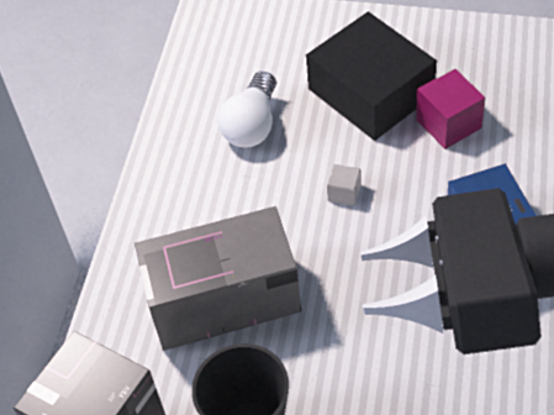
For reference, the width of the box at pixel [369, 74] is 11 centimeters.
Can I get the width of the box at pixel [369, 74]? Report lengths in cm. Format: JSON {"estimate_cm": 11}
